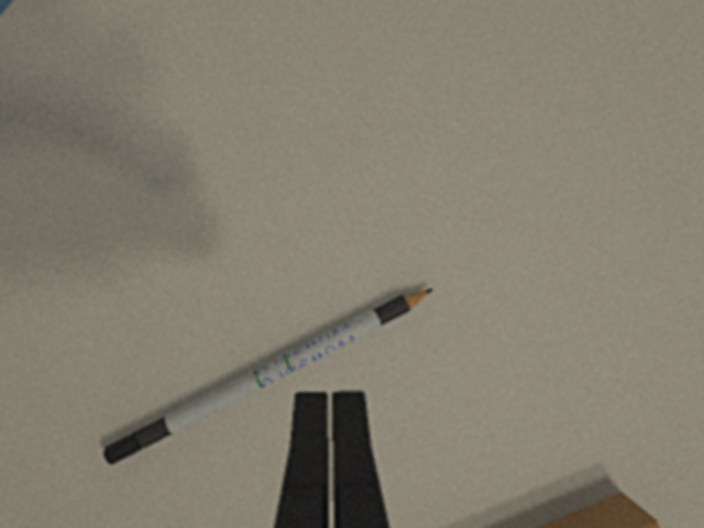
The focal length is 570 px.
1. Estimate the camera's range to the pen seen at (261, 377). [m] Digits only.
0.22
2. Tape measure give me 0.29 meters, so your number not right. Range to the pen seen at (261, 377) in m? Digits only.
0.29
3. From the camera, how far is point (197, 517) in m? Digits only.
0.302
